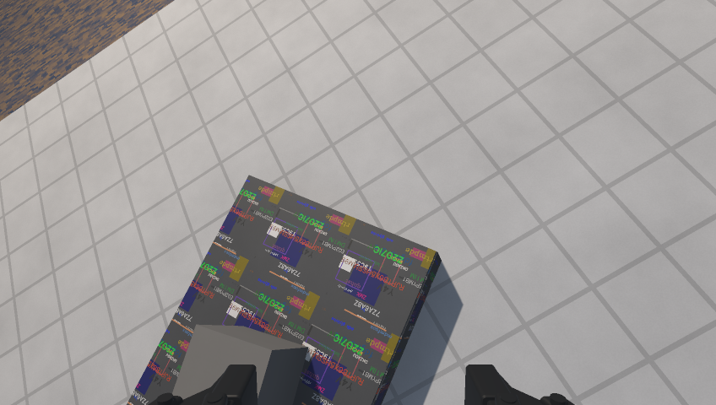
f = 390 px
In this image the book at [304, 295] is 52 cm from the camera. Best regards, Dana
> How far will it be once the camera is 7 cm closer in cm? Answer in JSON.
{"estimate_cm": 45}
